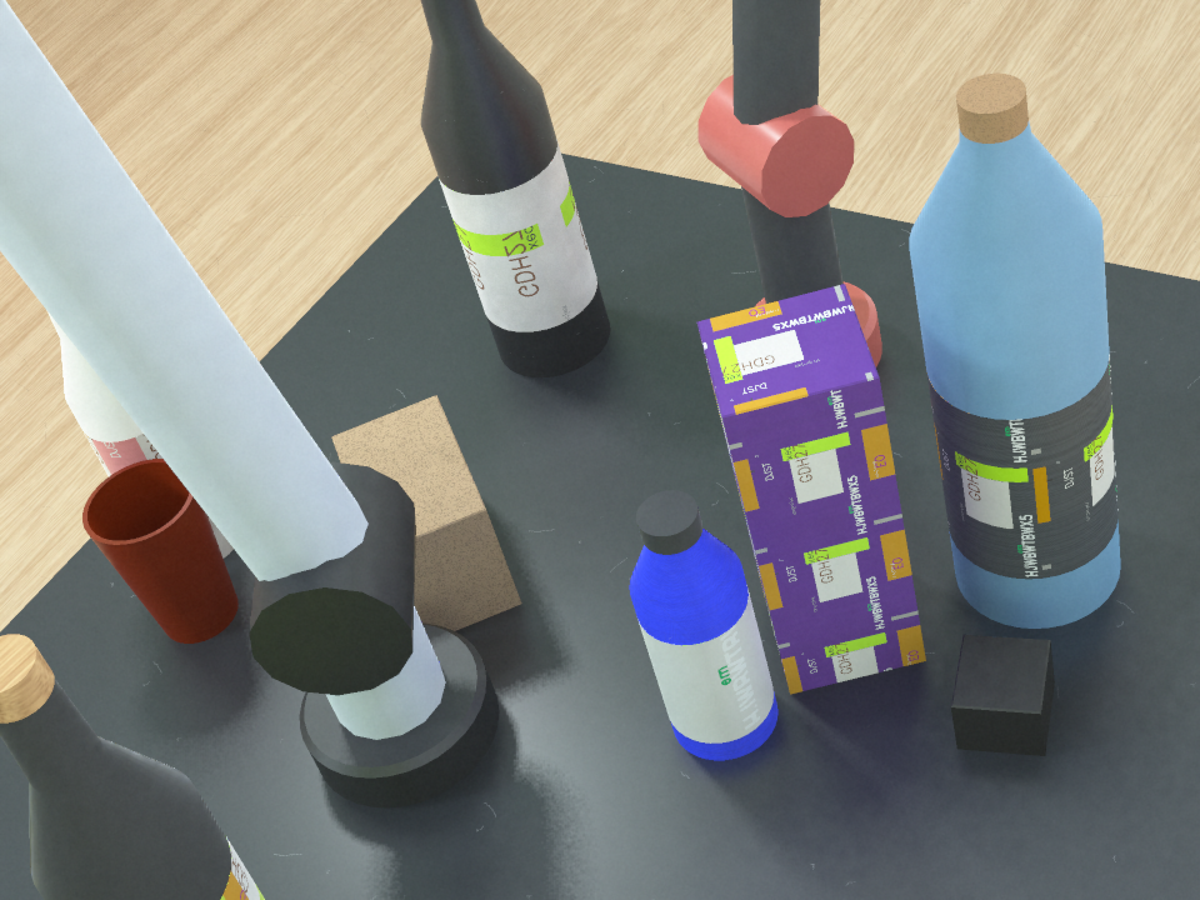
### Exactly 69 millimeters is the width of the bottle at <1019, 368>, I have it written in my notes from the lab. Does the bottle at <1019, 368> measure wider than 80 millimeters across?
No

